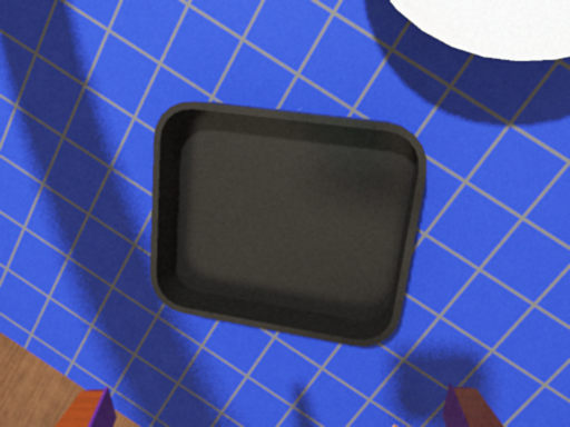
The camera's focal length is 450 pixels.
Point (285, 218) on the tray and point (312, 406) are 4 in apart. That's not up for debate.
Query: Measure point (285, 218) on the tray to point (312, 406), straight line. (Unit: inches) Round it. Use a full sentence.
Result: The segment joining point (285, 218) on the tray and point (312, 406) has a length of 4 in.
